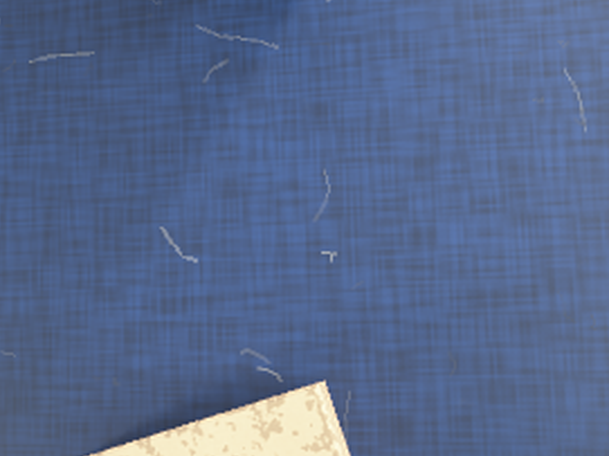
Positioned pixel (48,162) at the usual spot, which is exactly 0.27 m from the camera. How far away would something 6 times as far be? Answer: 1.62 m
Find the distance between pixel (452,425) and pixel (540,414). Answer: approx. 0.02 m
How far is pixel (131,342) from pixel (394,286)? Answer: approx. 0.07 m
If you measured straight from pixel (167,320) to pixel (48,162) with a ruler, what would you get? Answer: approx. 0.05 m
